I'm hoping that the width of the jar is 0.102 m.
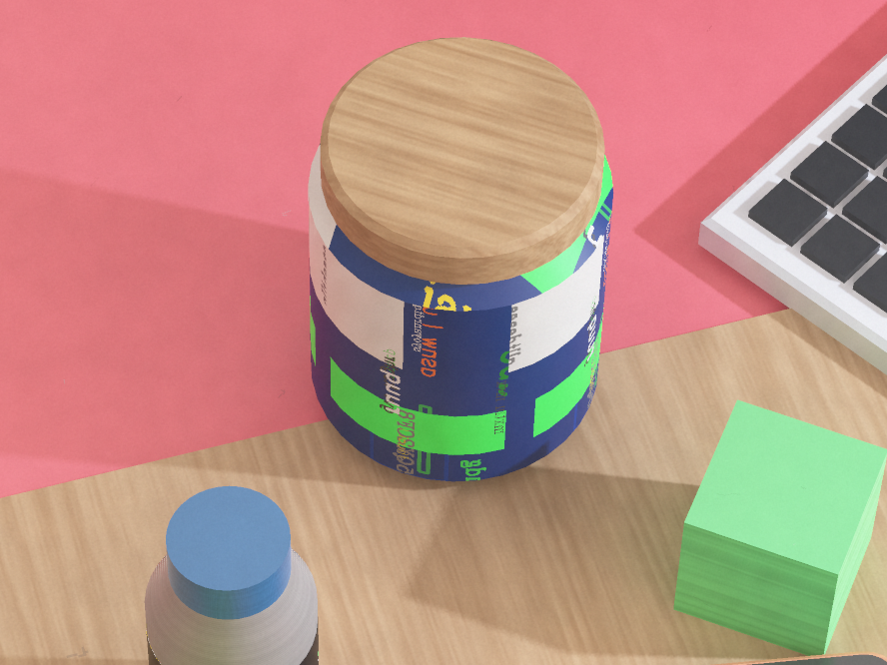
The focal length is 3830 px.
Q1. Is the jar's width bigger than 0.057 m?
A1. yes

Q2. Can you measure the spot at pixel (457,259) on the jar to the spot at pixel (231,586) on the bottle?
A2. The distance is about 0.107 m.

